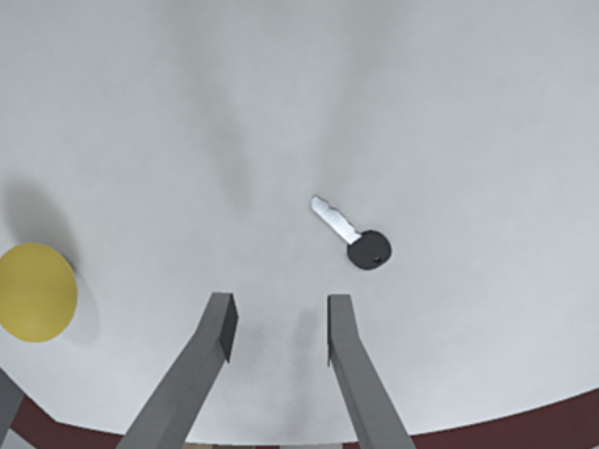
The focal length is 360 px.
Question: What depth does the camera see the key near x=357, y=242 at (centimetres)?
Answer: Maybe 16.5 centimeters.

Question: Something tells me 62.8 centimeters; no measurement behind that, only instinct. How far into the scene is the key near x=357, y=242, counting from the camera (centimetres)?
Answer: Depth: 16.5 centimeters.

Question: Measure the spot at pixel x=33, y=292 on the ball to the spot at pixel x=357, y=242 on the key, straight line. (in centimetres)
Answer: About 16.6 centimeters apart.

